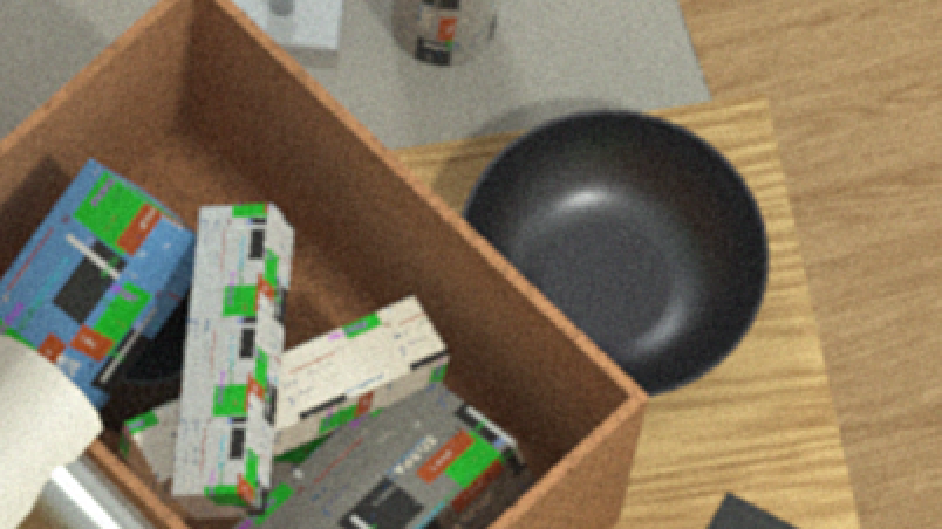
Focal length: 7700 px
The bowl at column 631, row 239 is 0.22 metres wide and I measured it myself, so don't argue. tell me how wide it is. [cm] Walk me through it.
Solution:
Real span ≈ 22.0 cm (as stated)
So the width is 22.0 cm.
